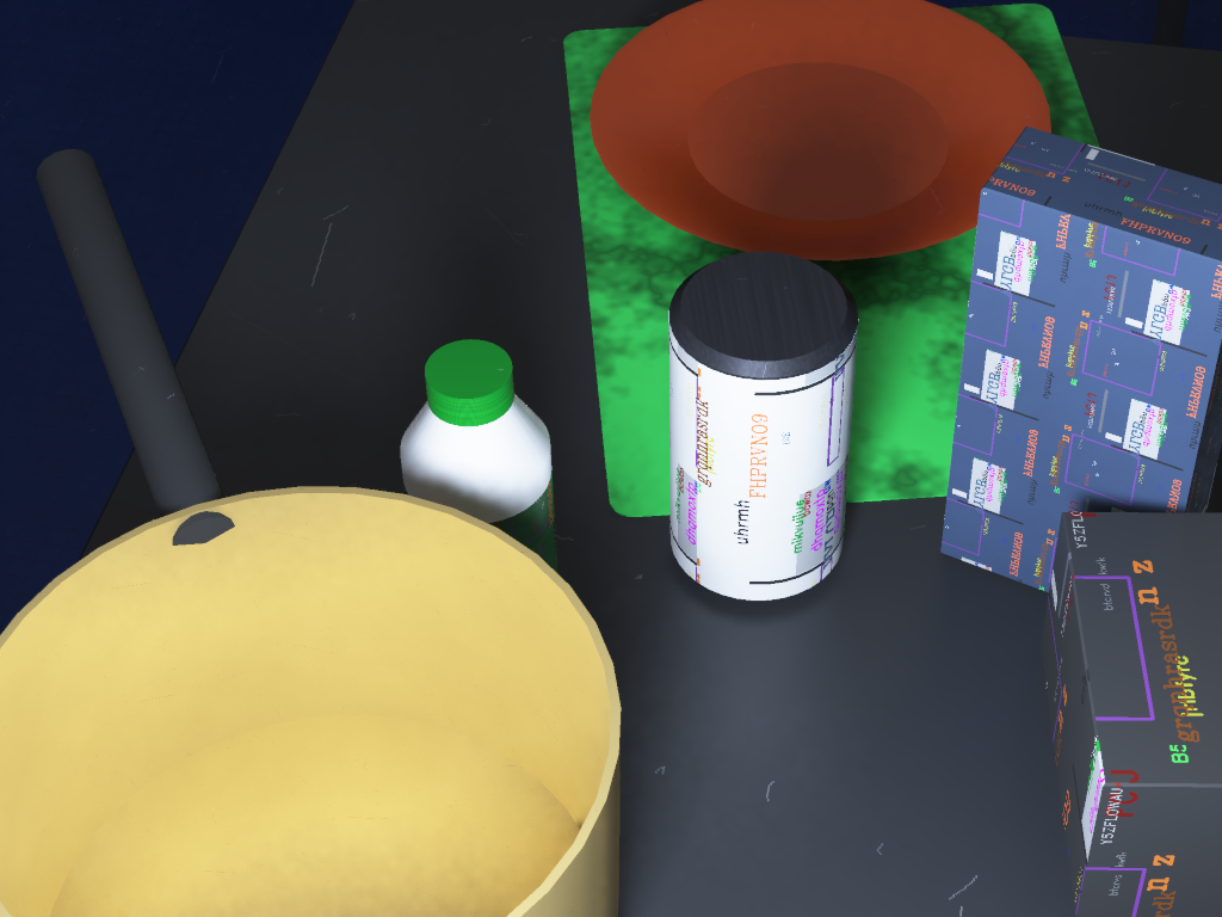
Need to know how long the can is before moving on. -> ~13.2 cm
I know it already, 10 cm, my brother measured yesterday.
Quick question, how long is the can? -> 10 cm
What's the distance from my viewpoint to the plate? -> ~82.8 cm
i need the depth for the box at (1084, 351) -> ~60.9 cm
